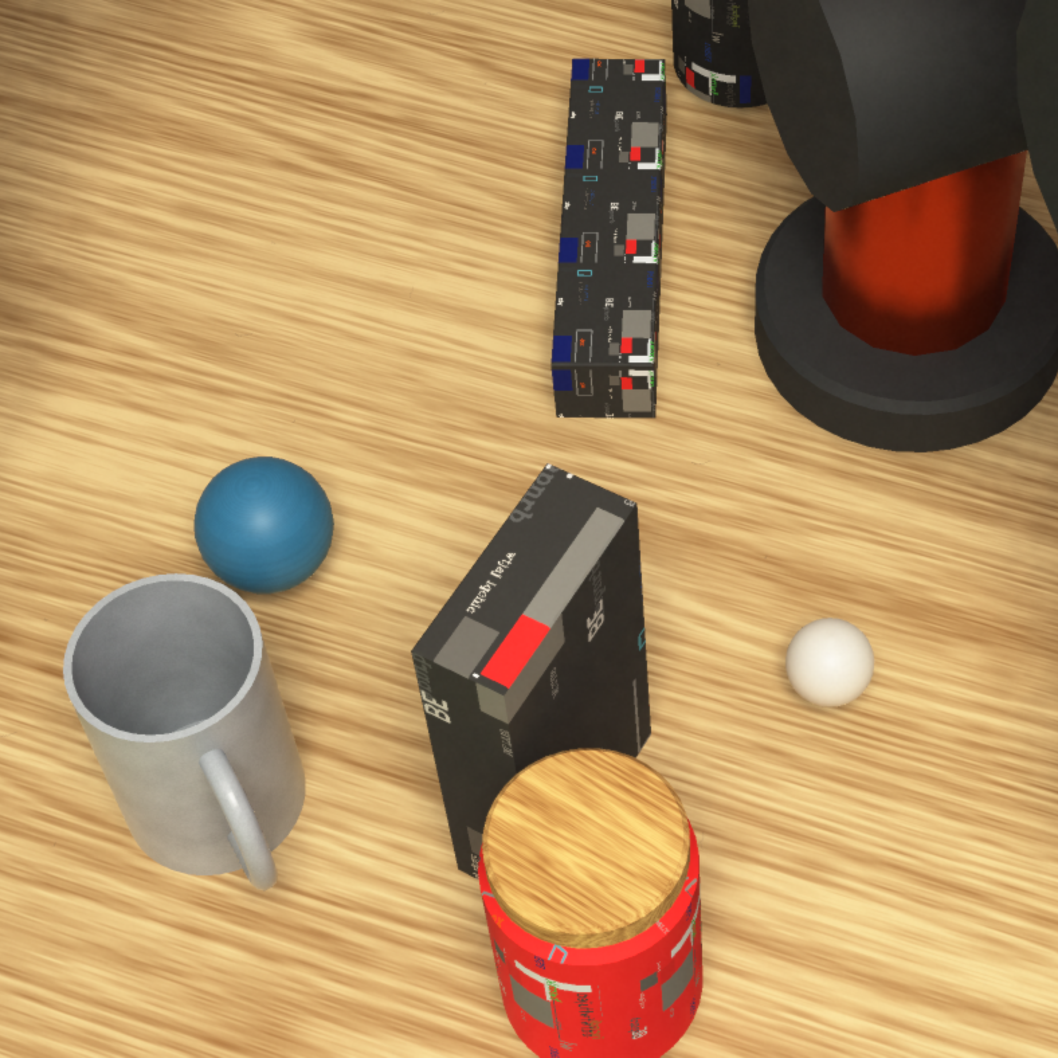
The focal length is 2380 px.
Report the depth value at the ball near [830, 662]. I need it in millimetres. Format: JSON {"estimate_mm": 940}
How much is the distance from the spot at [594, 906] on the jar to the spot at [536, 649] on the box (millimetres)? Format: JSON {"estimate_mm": 87}
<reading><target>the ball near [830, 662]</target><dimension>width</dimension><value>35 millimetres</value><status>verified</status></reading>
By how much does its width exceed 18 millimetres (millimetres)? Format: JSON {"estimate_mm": 17}
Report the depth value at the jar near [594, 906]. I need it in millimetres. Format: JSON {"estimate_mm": 792}
